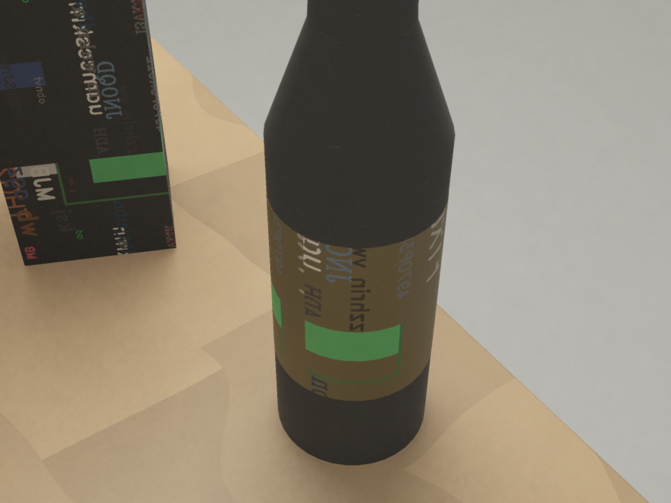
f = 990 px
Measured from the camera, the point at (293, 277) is 33 centimeters away.
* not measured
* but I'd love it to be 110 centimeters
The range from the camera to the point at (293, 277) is 33 centimeters.
